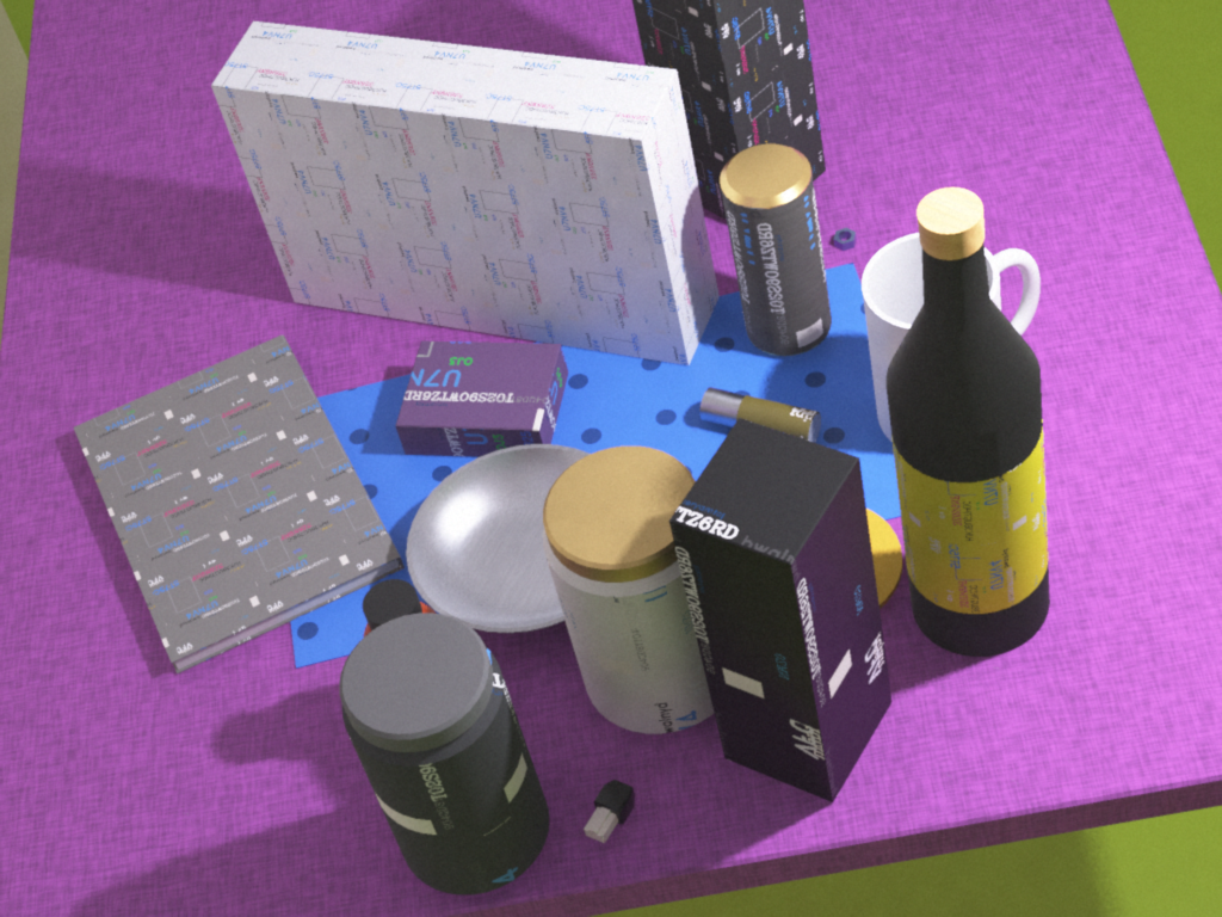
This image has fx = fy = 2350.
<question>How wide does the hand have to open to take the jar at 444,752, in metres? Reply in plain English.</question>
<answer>The width of the jar at 444,752 is 0.079 m.</answer>
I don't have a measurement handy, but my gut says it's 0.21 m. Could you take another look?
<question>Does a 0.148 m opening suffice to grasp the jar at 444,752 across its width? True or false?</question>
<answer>true</answer>
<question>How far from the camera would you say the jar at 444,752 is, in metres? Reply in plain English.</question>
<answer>The depth of the jar at 444,752 is 1.135 m.</answer>
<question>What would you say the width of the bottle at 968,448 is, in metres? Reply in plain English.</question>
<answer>The bottle at 968,448 measures 0.074 m across.</answer>
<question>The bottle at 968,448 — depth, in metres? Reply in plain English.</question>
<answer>The bottle at 968,448 has a depth from the camera of 1.146 m.</answer>
